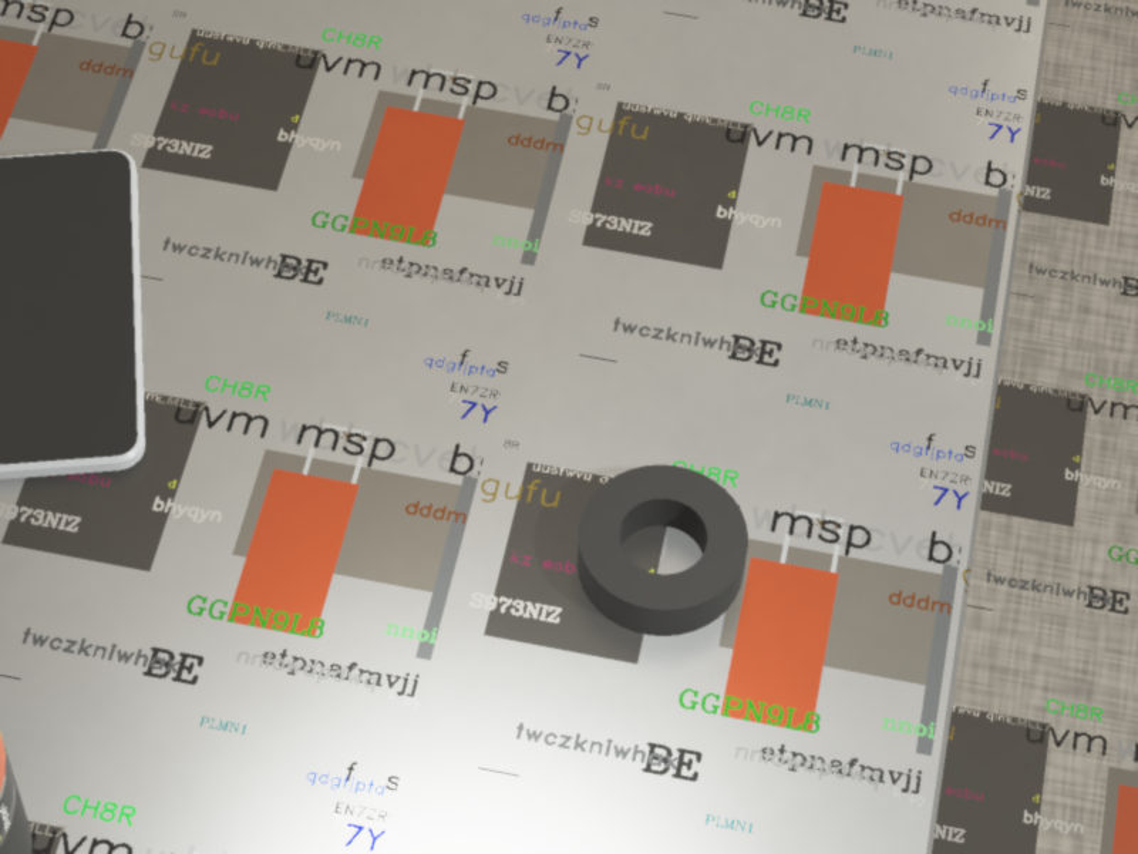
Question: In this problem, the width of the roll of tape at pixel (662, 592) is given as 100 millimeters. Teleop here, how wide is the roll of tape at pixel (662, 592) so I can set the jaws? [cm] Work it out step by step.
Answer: True span = 10.0 cm (your figure)
There's nothing to calculate: the width is 10.0 cm.
